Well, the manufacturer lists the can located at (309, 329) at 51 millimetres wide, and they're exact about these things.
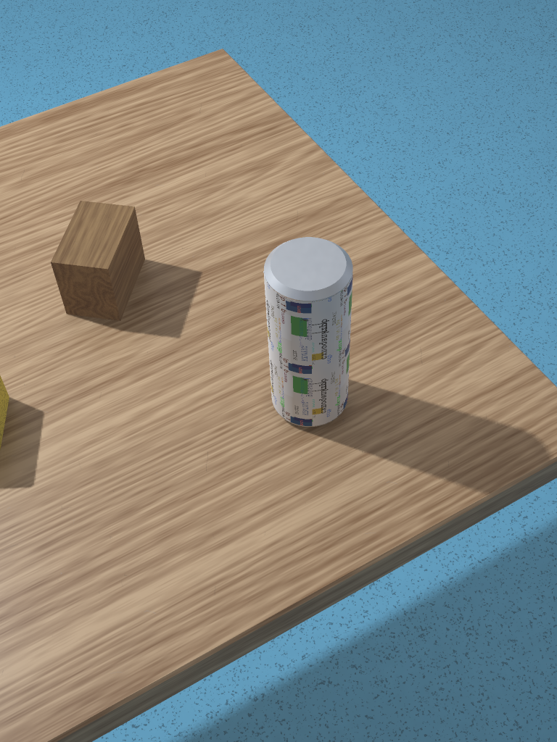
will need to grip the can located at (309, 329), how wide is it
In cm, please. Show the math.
Physical span = 5.1 cm (as stated)
There's nothing to calculate: the width is 5.1 cm.
